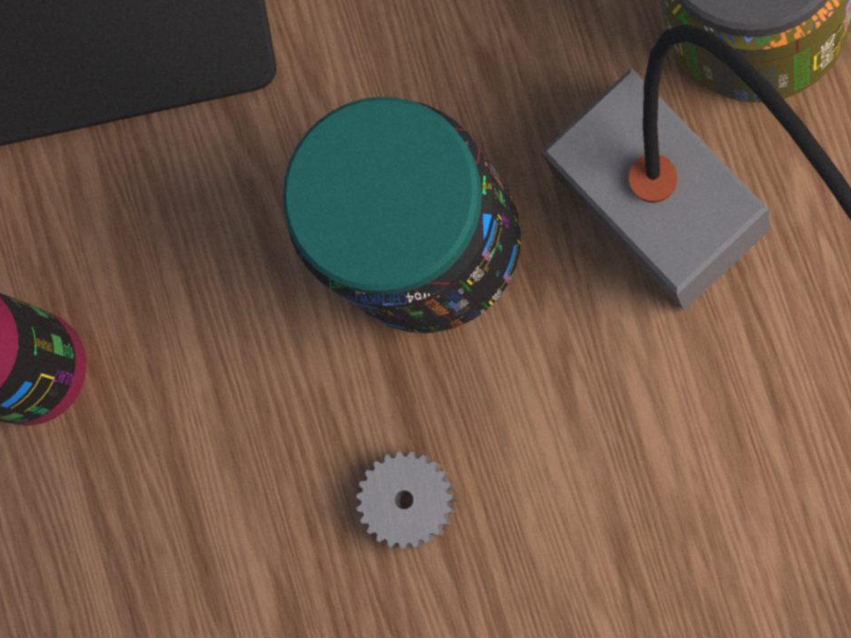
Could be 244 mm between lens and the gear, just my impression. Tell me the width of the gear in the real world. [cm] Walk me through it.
Distance from the camera: about 95.0 cm
Endpoints: (361, 500), (455, 500)
Span in the image = 455 - 361 = 94 px
Focal length: about 2180 px
Real span = distance from the camera * span in the image / focal length = 95.0 * 94 / 2180 = 4.1 cm
